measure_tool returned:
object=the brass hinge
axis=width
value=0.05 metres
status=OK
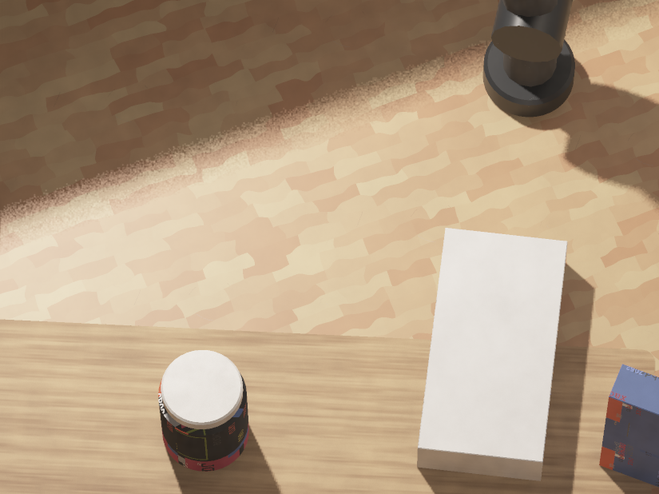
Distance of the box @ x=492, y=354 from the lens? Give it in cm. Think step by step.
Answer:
Real span ≈ 12.6 cm
Edges: (430, 347), (553, 361)
Span in the image = √((553 − 430)² + (361 − 347)²) = 124 px
Focal length ≈ 4130 px
Depth = focal length × real span / span in the image = 4130 × 12.6 / 124 = 419.7 cm
